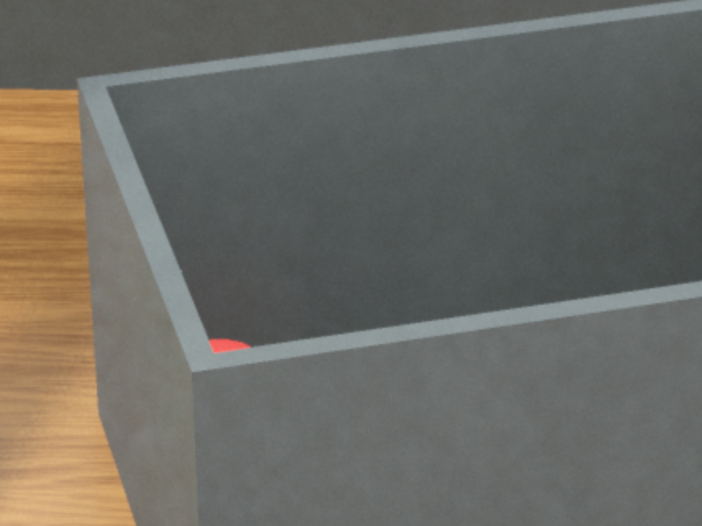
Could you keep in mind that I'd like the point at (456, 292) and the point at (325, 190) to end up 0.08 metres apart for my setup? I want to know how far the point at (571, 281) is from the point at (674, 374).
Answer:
About 0.32 metres
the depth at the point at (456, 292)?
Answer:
About 1.77 metres
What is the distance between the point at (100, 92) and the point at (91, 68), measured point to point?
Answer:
About 0.63 metres
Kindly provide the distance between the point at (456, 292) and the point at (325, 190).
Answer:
About 0.11 metres
